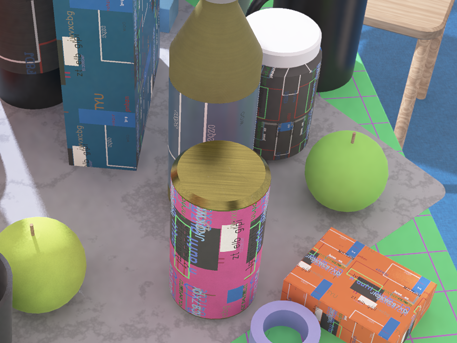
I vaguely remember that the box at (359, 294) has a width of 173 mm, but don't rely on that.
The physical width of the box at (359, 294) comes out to 93 mm.
